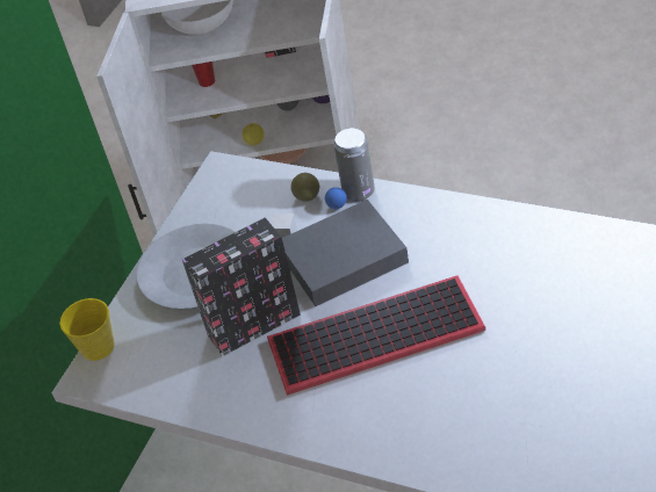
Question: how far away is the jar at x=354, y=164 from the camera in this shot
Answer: 2.14 m

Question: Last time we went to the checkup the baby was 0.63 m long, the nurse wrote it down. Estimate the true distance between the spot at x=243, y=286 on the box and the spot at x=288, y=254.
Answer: 0.19 m

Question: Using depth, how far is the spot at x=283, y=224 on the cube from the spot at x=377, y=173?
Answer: 1.47 m

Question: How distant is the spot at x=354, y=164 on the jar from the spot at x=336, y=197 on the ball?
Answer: 0.08 m

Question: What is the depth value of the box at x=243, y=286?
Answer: 1.91 m

